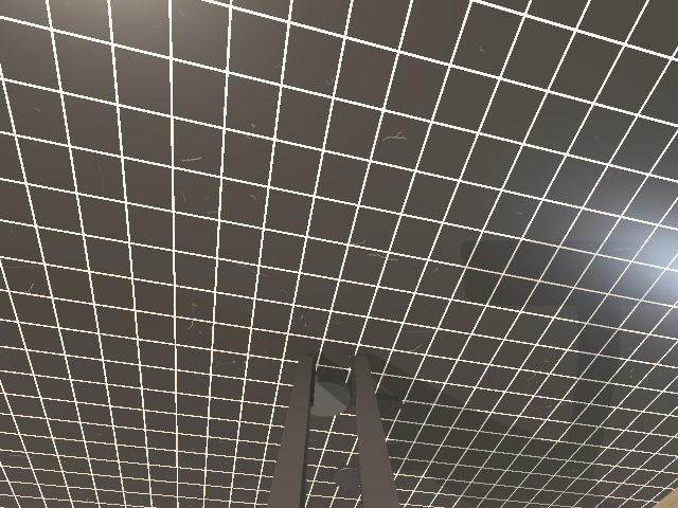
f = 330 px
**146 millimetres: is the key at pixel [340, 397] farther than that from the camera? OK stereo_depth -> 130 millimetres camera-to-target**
no

